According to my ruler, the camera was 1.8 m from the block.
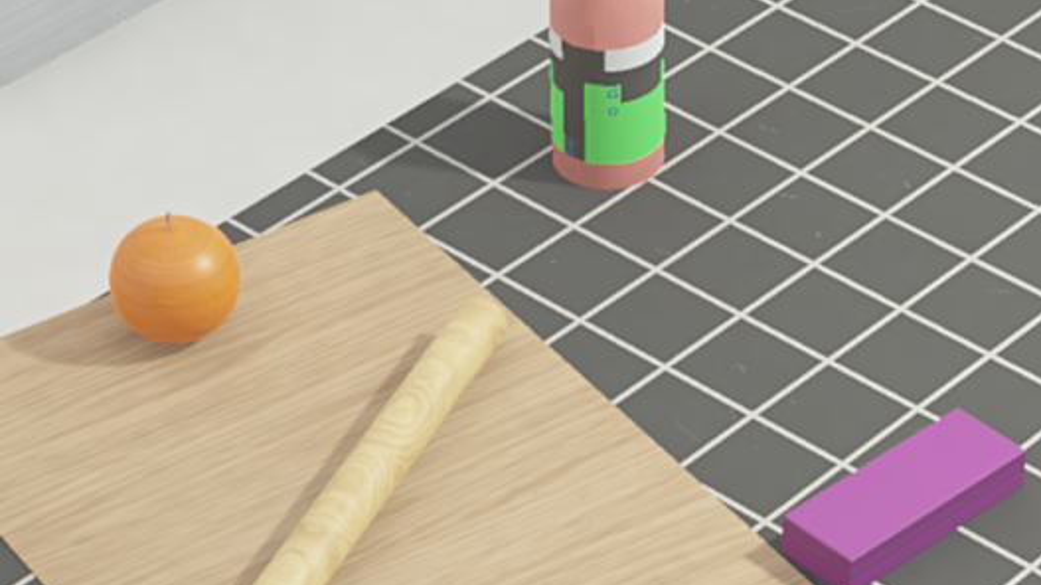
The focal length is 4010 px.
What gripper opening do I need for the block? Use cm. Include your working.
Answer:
Depth: about 180.0 cm (your figure)
Edges: (876, 458), (932, 545)
Span in the image = sqrt((932 - 876)^2 + (545 - 458)^2) = 103 px
Physical span = depth * span in the image / focal length = 180.0 * 103 / 4010 = 4.6 cm
